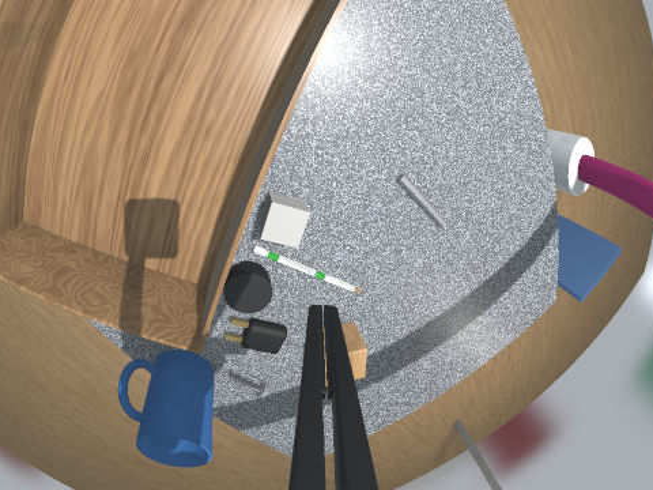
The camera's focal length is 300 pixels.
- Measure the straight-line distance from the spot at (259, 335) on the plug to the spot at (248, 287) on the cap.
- approx. 6.1 cm
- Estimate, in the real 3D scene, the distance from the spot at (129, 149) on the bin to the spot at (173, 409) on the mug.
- approx. 23.2 cm
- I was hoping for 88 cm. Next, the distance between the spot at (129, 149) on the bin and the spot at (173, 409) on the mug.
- approx. 23.2 cm
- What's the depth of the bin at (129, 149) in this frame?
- approx. 19.2 cm
